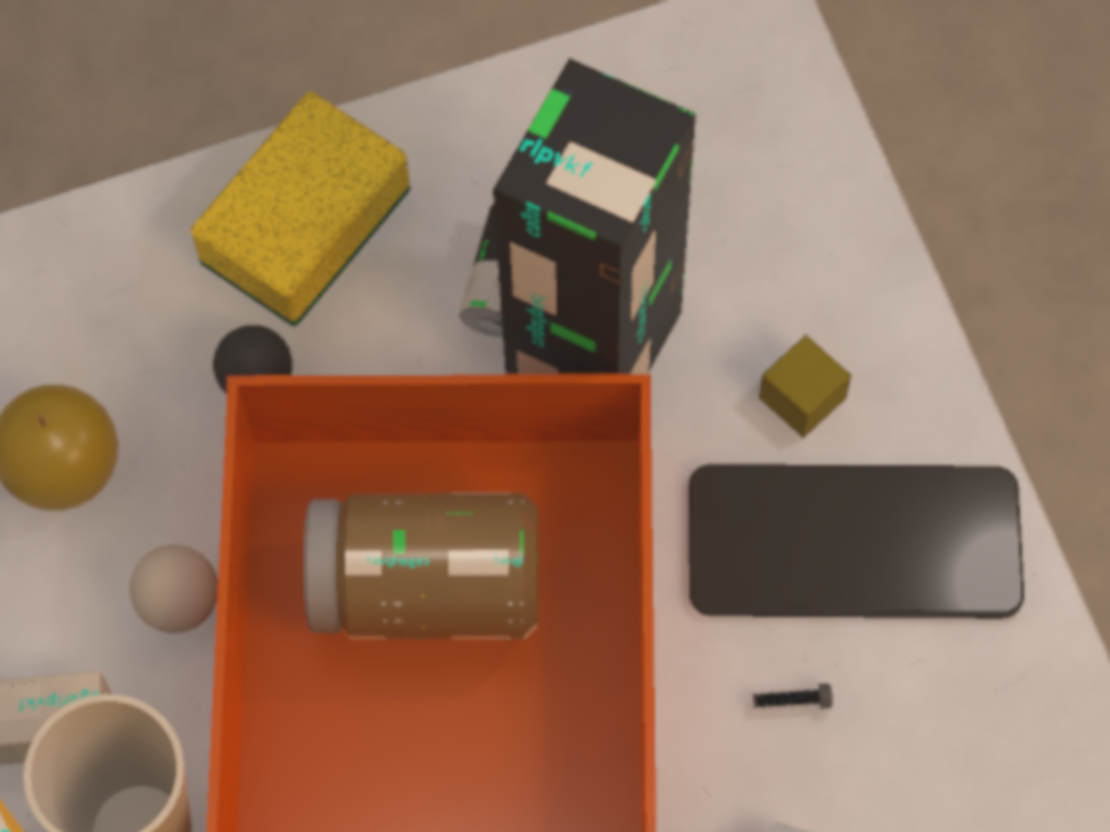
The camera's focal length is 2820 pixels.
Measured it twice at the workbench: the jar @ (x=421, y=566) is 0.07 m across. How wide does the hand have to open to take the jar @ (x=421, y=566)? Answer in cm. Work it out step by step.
Physical size ≈ 7.0 cm (from the question)
Answer: 7.0 cm
